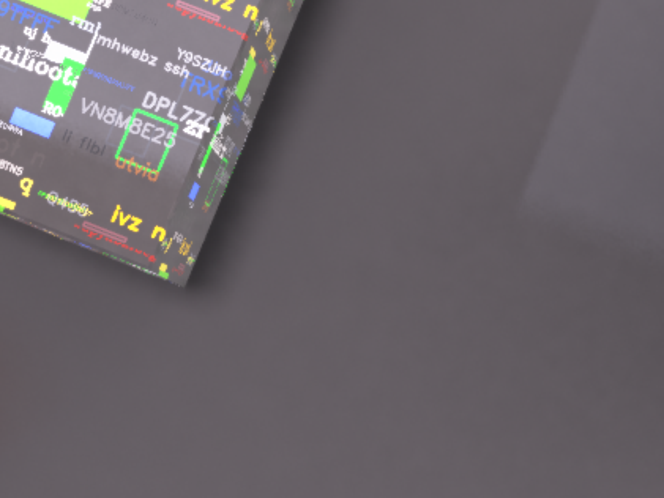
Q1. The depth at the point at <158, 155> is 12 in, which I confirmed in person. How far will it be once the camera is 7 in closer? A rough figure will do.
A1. 5 in

